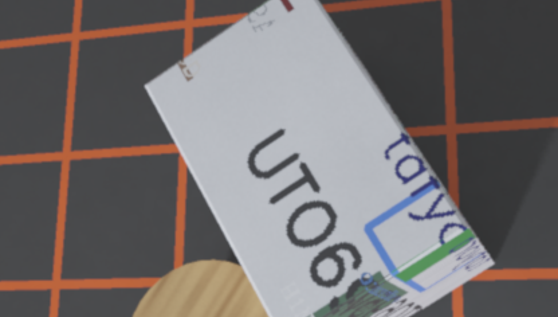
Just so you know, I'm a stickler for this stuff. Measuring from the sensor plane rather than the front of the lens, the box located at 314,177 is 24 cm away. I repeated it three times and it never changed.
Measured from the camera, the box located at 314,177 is 24 cm away.
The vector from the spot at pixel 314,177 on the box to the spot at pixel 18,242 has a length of 16 cm.
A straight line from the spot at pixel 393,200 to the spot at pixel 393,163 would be 1 cm long.
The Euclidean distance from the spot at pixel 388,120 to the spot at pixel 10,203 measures 18 cm.
